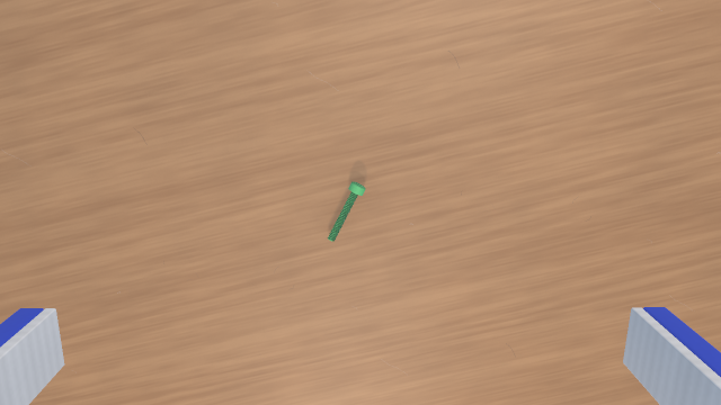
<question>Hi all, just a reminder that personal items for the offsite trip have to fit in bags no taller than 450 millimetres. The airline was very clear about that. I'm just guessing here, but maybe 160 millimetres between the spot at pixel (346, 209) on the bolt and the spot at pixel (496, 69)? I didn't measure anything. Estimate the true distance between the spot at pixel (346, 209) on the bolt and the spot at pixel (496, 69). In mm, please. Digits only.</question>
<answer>143</answer>
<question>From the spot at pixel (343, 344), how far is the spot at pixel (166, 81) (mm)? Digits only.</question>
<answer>234</answer>
